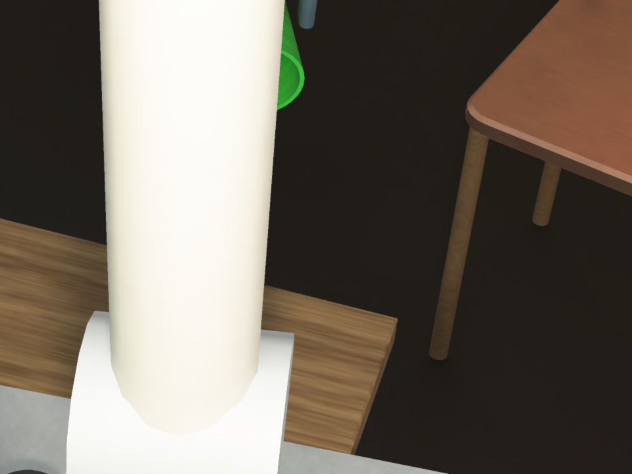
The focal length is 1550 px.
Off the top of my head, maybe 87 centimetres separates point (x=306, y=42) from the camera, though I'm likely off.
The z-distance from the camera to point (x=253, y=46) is 68 centimetres.
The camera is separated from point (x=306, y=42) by 295 centimetres.
